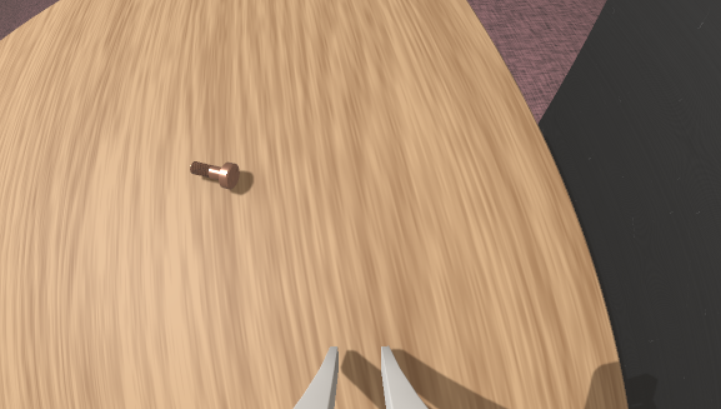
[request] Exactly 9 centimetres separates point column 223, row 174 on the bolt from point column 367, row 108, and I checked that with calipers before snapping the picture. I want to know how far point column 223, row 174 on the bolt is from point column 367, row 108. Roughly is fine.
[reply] 9 centimetres, as you mentioned.
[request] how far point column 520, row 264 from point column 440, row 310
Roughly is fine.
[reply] 5 centimetres
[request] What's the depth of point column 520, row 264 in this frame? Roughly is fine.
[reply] That's 17 centimetres.
